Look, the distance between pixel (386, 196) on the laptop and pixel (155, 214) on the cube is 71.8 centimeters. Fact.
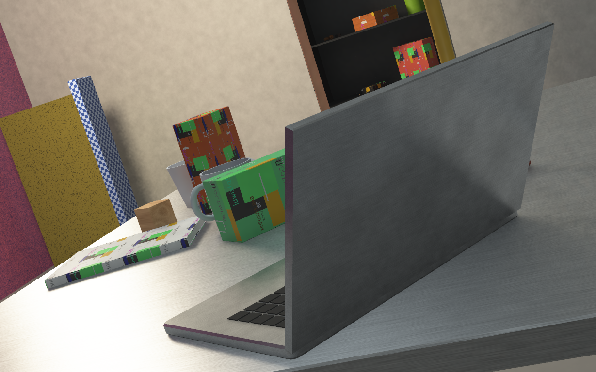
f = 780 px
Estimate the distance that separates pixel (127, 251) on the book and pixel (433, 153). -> ~61.6 centimeters
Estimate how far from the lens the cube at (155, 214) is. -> ~121.2 centimeters
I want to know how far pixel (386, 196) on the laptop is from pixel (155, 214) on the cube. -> 71.8 centimeters
